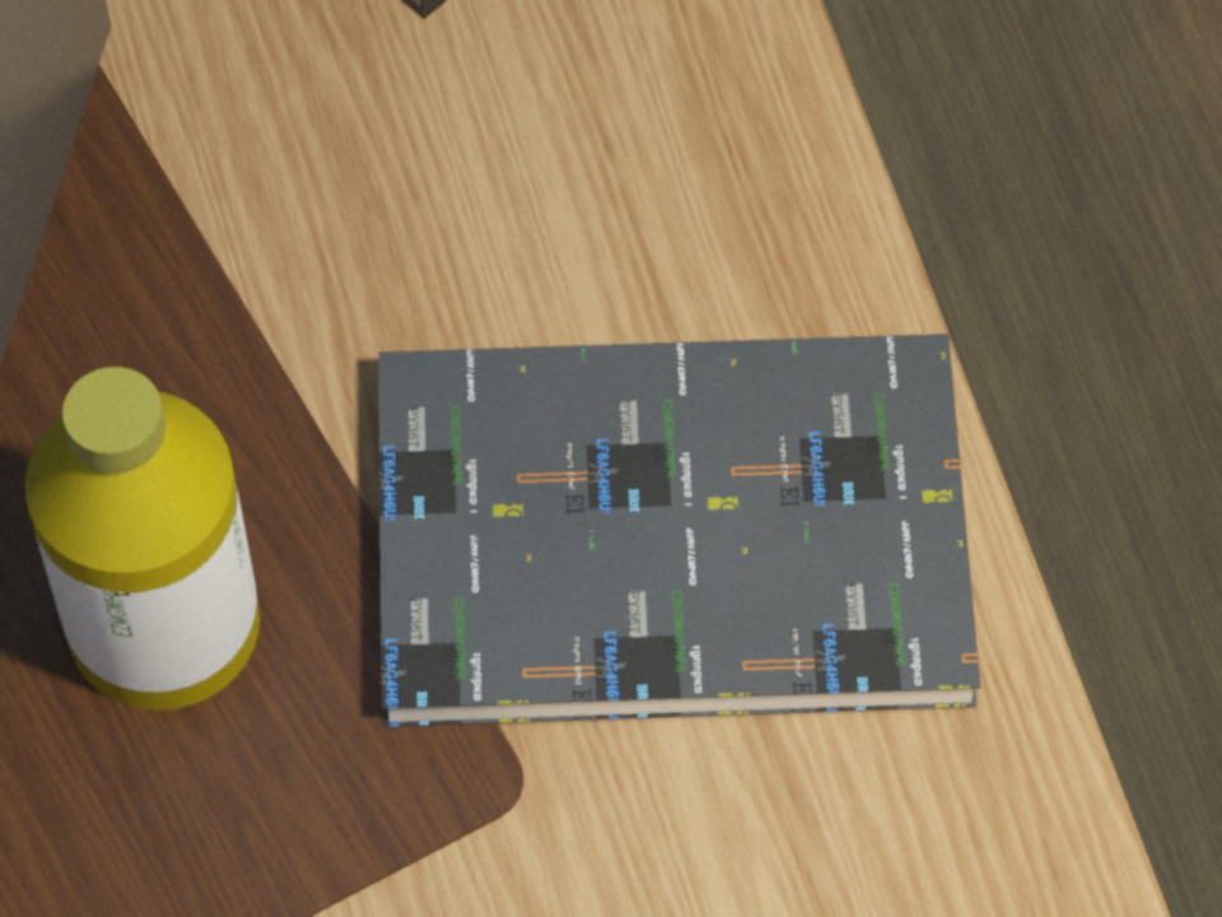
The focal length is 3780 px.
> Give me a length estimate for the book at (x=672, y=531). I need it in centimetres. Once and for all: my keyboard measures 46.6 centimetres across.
The span of the book at (x=672, y=531) along its longest direction is 19.9 centimetres.
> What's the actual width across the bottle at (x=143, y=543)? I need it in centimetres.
The true width of the bottle at (x=143, y=543) is 6.4 centimetres.
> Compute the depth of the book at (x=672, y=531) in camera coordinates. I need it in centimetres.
The distance between the lens and the book at (x=672, y=531) is 128.6 centimetres.
